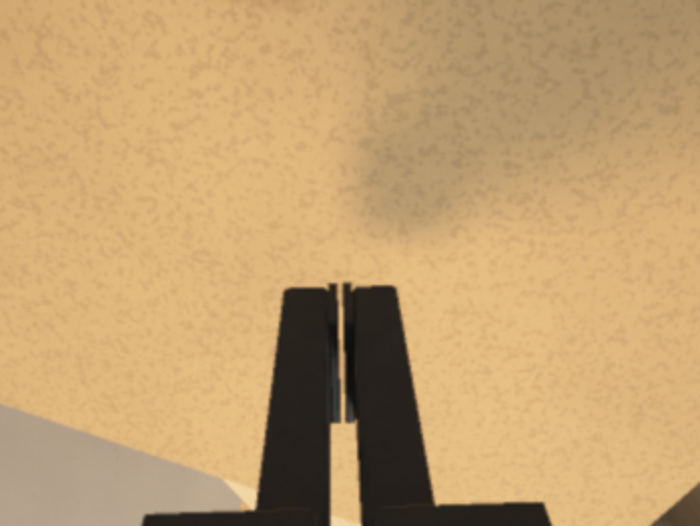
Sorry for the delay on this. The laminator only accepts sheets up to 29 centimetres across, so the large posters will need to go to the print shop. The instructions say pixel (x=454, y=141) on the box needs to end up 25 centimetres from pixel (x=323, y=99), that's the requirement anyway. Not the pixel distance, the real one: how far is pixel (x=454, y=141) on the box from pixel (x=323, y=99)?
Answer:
3 centimetres.
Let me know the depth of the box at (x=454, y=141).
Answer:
15 centimetres.
